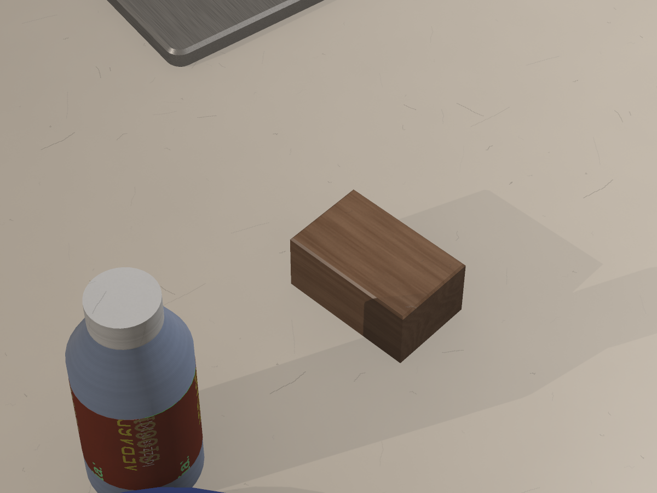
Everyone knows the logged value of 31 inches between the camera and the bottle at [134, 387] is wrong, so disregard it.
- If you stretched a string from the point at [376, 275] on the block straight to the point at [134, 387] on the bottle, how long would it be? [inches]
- 5.7 inches
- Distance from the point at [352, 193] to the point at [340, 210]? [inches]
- 0.5 inches
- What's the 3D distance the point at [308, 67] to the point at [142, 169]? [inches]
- 4.3 inches
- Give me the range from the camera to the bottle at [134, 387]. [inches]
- 25.4 inches
